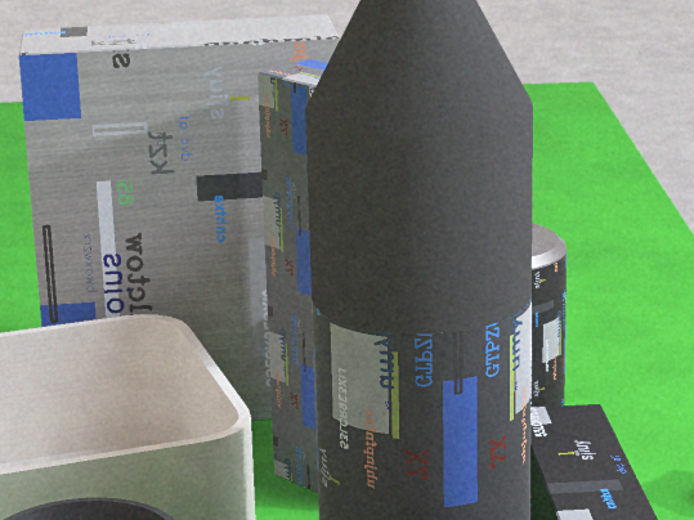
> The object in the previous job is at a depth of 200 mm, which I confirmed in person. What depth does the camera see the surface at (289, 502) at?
Approximately 948 mm.
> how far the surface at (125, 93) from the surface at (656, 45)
Approximately 3633 mm.
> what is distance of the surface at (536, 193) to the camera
Approximately 1408 mm.
